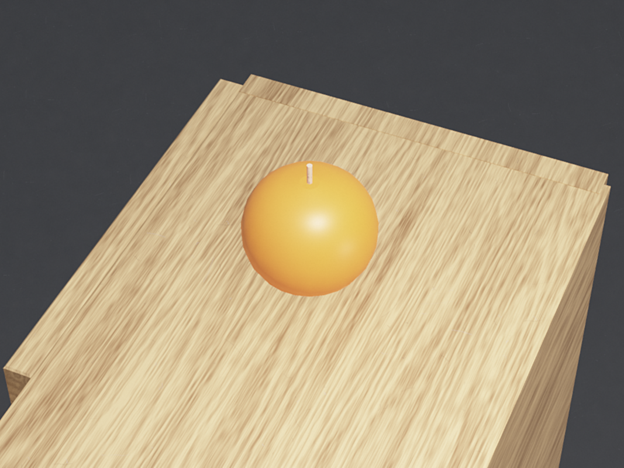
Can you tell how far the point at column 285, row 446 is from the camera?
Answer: Looks like 665 millimeters.
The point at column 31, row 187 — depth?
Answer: It's 2513 millimeters away.
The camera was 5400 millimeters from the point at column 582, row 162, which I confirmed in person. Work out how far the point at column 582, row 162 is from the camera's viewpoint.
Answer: 5400 millimeters.
